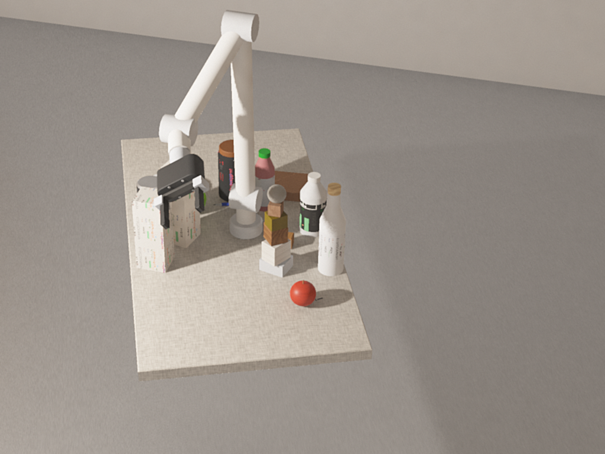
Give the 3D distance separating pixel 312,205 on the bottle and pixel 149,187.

Approx. 0.4 m.

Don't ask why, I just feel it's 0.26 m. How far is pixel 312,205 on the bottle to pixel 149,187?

Approx. 0.4 m.

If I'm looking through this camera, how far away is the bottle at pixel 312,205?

Approx. 2.75 m.

